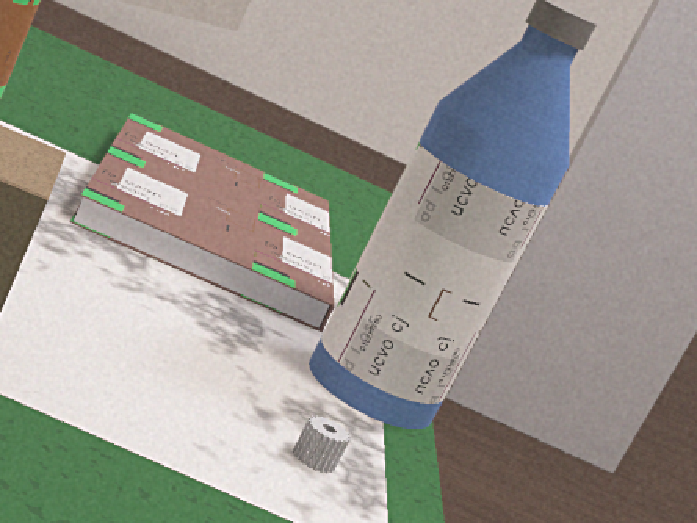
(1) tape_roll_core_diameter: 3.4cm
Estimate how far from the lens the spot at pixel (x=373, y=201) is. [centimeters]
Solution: around 107.5cm
